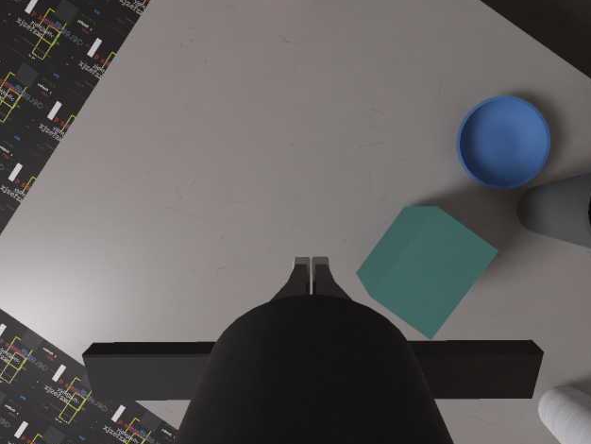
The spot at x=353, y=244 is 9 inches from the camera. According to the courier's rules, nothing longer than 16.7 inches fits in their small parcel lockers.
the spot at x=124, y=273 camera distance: 9.4 inches
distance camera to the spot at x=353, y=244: 9 inches
